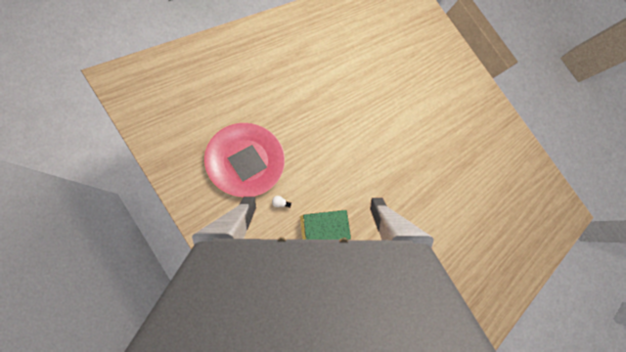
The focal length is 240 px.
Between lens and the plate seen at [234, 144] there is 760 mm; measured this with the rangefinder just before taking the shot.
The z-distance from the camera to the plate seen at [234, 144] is 760 mm.
